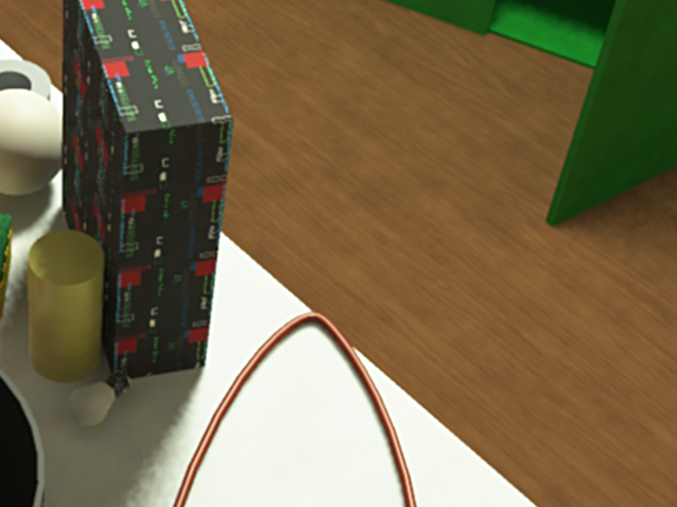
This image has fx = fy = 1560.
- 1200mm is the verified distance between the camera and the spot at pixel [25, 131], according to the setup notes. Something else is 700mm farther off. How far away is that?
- That would be 1900mm.
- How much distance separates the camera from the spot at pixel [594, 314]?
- The depth is 2702mm.
